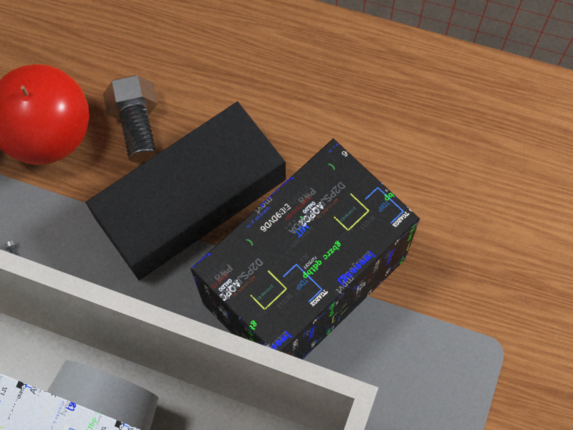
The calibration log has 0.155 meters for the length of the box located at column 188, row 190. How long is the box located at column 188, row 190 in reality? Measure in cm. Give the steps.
Real size ≈ 15.5 cm, as given
So the length is 15.5 cm.
